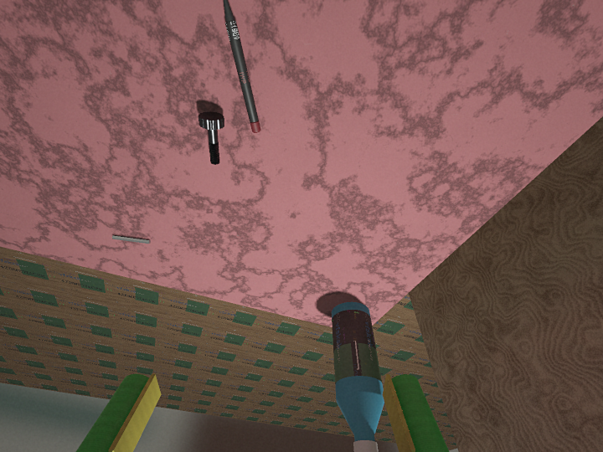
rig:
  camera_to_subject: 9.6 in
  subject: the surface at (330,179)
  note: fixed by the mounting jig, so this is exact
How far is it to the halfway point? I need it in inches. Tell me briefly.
That comes to 4.8 in.

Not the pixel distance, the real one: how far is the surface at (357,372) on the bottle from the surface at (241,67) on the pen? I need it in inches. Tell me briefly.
It comes to 12.1 in.

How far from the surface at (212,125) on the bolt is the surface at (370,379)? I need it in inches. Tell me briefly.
Straight line: 11.5 in.

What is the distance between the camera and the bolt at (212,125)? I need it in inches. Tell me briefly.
7.8 in from the camera.

